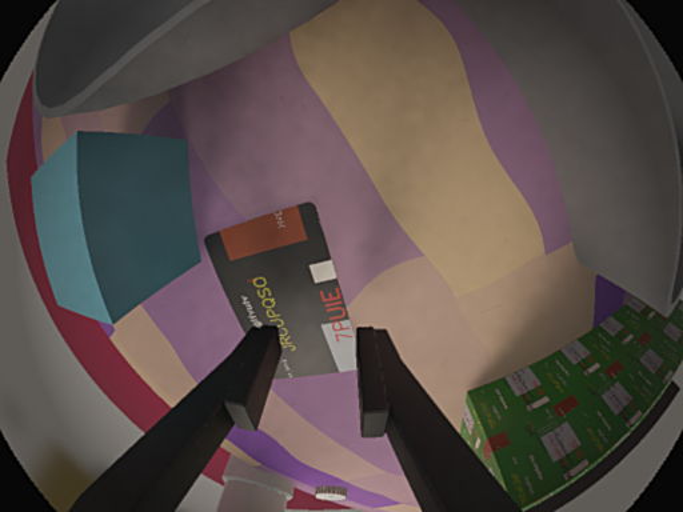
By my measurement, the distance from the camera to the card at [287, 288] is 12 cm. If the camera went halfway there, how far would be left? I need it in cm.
6
